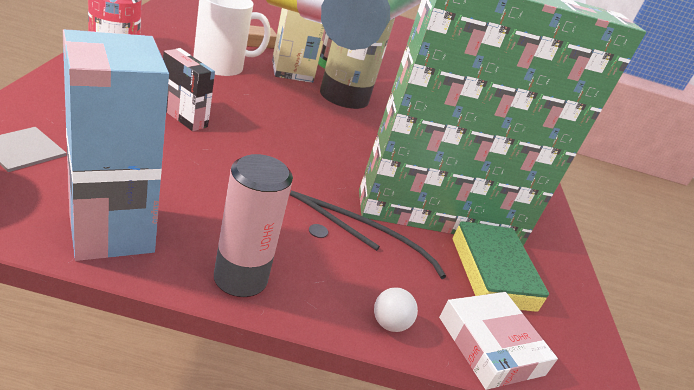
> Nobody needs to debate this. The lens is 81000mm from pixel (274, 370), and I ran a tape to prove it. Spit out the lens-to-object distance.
81000mm can't be right. It looks like about 1396mm.
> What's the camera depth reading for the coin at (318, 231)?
635mm
